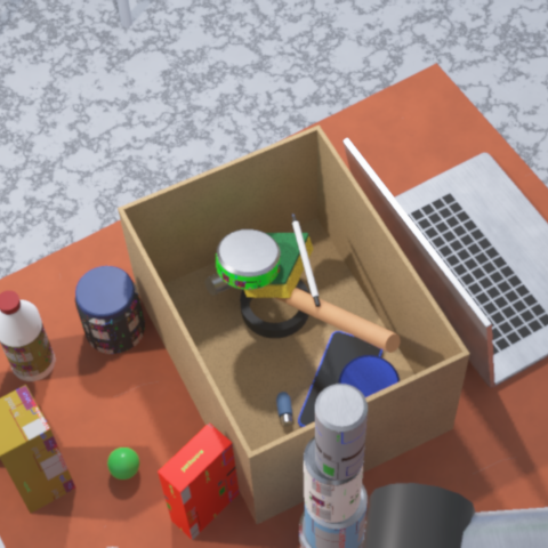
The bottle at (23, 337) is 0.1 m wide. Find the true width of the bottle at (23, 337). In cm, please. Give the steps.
Actual size ≈ 10.0 cm (from the question)
So the width is 10.0 cm.
